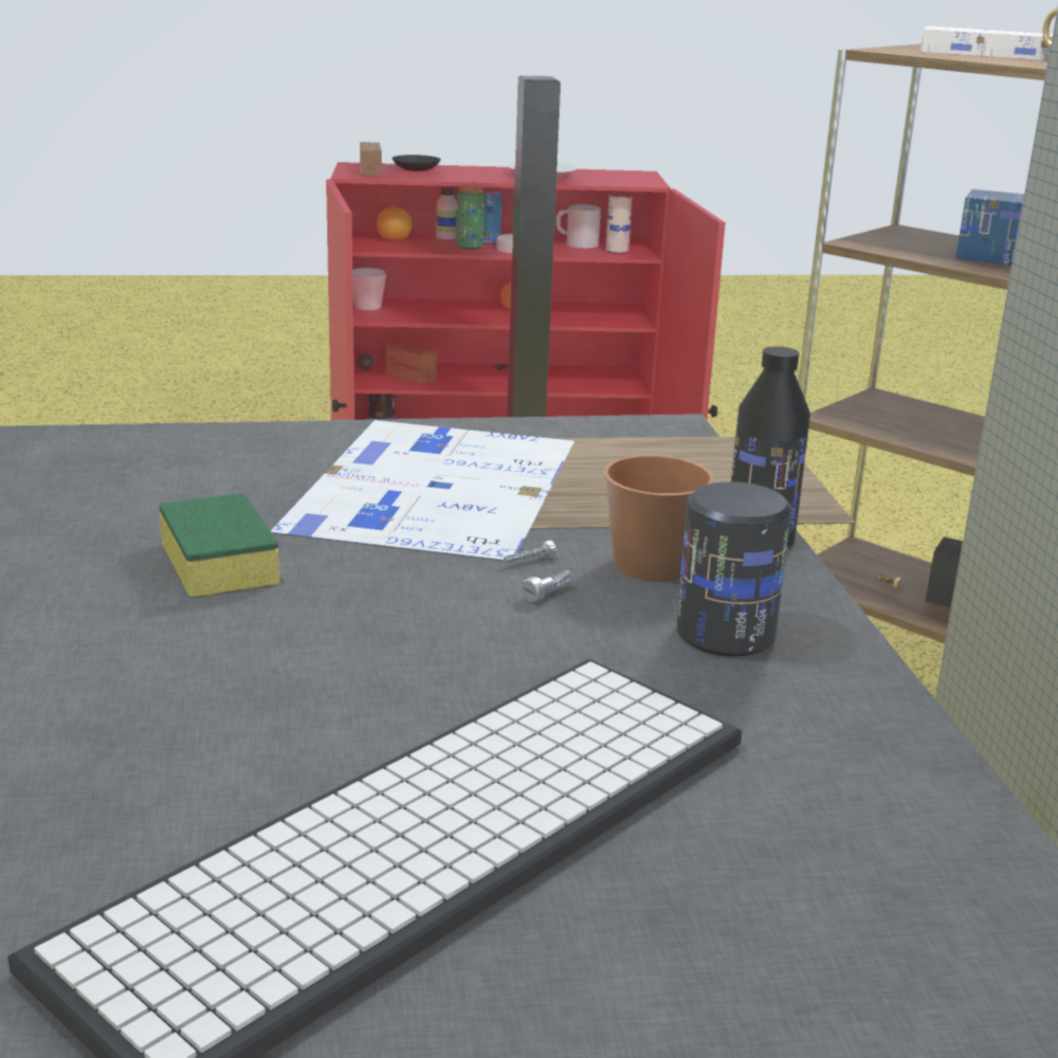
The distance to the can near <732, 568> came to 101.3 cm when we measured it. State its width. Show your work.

Depth ≈ 101.3 cm (your figure)
Edges: (681, 564), (783, 573)
Apparent span = √((783 - 681)² + (573 - 564)²) = 102 px
Focal length ≈ 1390 px
Physical span = depth × apparent span / focal length = 101.3 × 102 / 1390 = 7.4 cm
